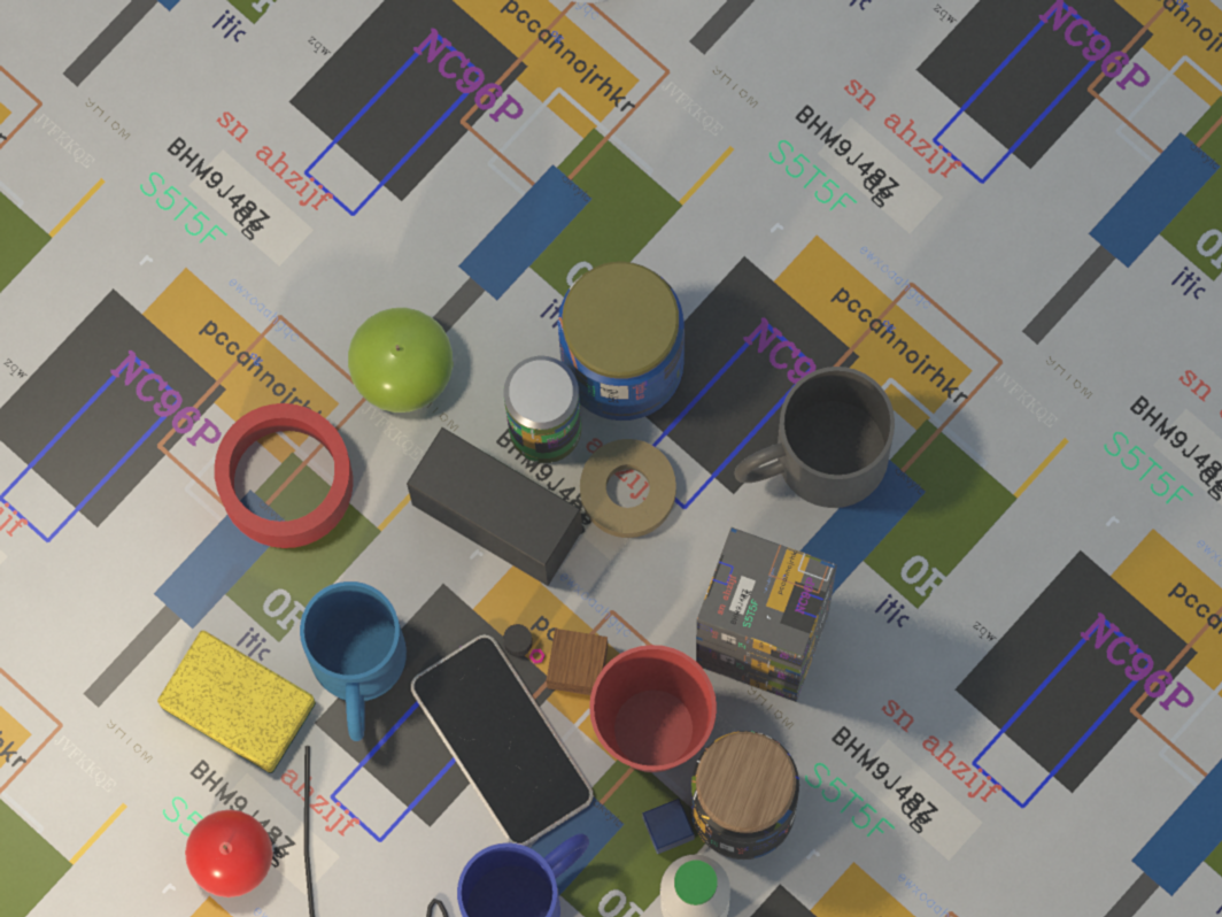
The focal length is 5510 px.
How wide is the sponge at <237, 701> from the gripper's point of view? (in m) 0.06 metres.
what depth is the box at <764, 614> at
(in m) 3.78 metres.
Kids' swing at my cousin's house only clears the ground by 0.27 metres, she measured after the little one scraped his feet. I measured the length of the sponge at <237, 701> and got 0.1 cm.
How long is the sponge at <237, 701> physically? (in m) 0.1 cm can't be right. It looks like about 0.1 metres.
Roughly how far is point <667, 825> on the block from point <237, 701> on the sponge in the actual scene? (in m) 0.32 metres.
